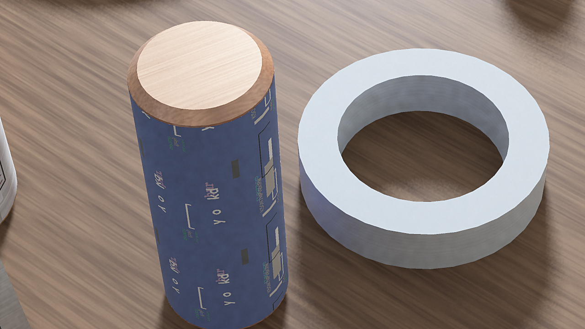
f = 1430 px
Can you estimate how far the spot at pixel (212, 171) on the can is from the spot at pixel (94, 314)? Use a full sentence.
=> The distance from the spot at pixel (212, 171) on the can to the spot at pixel (94, 314) is 12.2 cm.
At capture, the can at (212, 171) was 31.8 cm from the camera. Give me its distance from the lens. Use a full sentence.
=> Seen from the camera, the can at (212, 171) lies at a depth of 31.8 cm.
